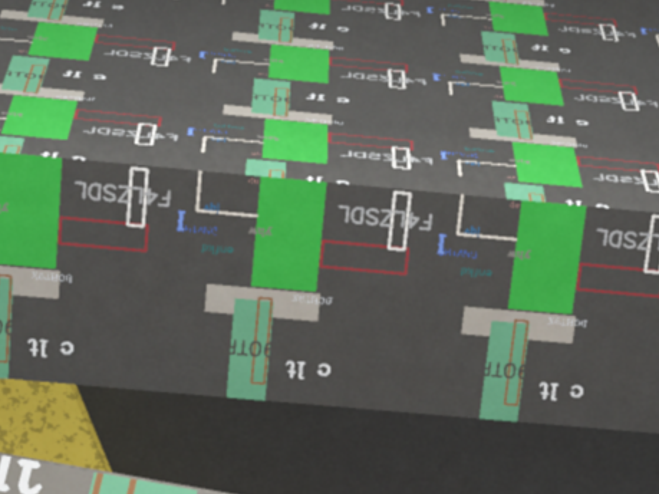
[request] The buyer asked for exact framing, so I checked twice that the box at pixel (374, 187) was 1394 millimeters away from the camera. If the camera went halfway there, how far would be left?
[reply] 697 millimeters
